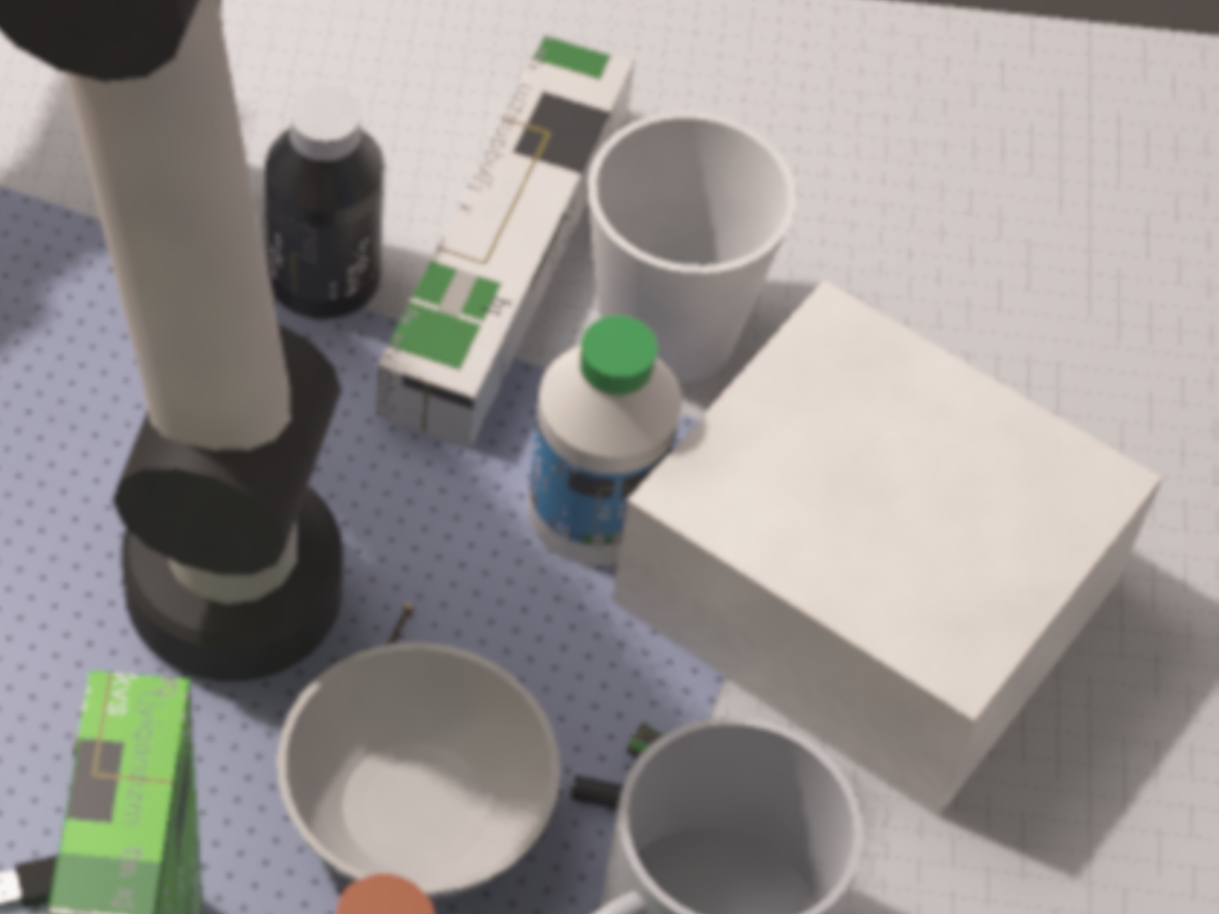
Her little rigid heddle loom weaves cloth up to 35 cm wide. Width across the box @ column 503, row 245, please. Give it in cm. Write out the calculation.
Distance ≈ 129.2 cm
Opposite edges: (454, 215), (554, 262)
Apparent span = √((554 - 454)² + (262 - 215)²) = 110 px
Focal length ≈ 2940 px
Physical span = distance · apparent span / focal length = 129.2 · 110 / 2940 = 4.8 cm
